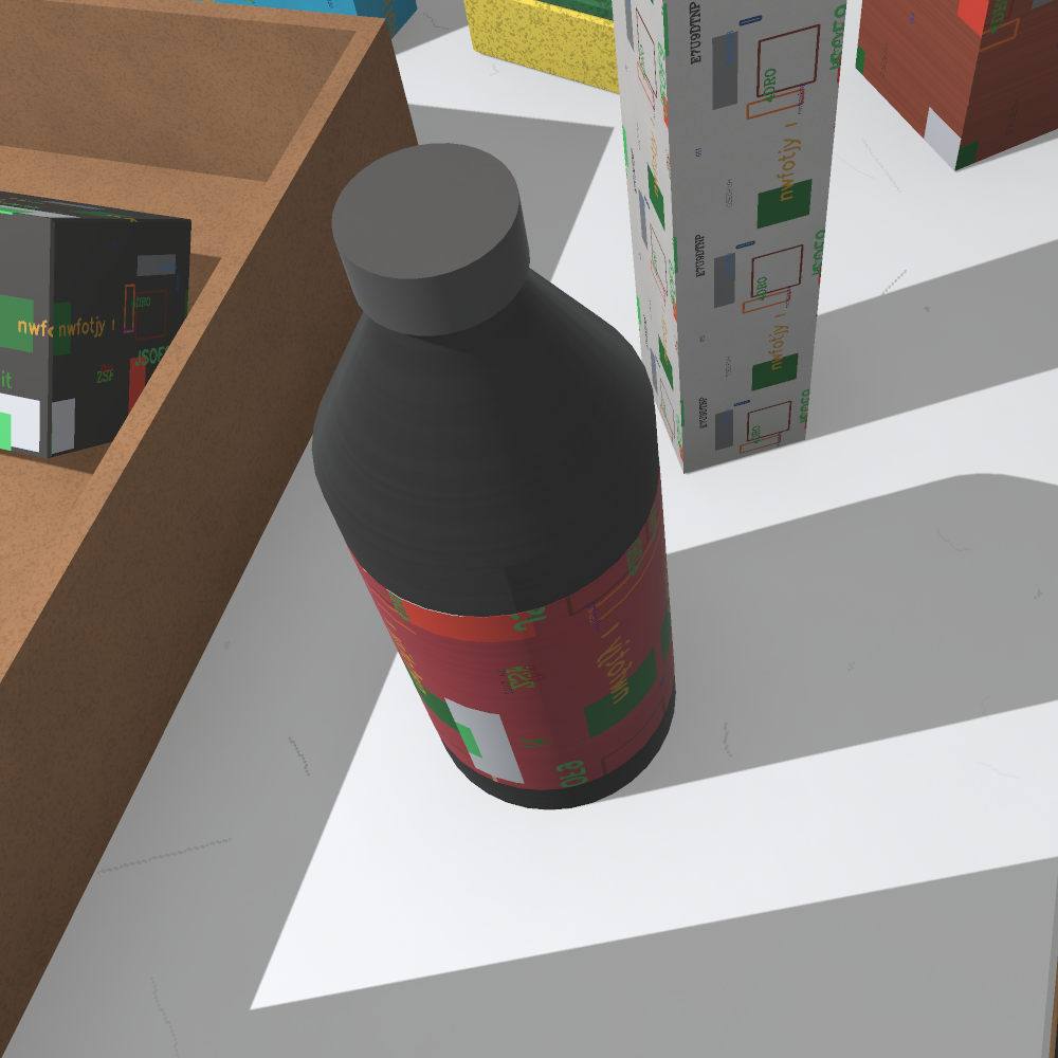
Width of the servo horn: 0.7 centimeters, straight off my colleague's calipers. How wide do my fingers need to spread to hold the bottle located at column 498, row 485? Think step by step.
Distance from the camera ≈ 23.6 cm
Edges: (321, 490), (658, 463)
Apparent size = √((658 - 321)² + (490 - 463)²) = 338 px
Focal length ≈ 1240 px
Real size = distance from the camera × apparent size / focal length = 23.6 × 338 / 1240 = 6.4 cm
